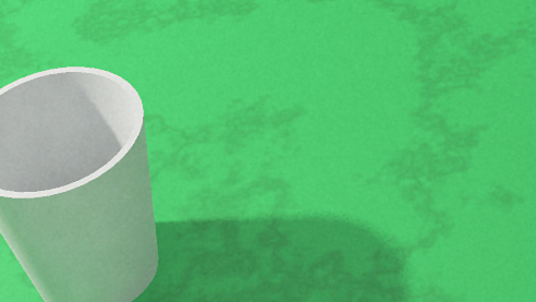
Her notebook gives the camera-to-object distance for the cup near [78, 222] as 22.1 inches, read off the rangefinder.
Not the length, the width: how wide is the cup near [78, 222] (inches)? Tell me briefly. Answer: The cup near [78, 222] has a width of 2.5 inches.
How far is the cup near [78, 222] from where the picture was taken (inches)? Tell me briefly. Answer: Relative to the camera, the cup near [78, 222] sits at a depth of 22.1 inches.
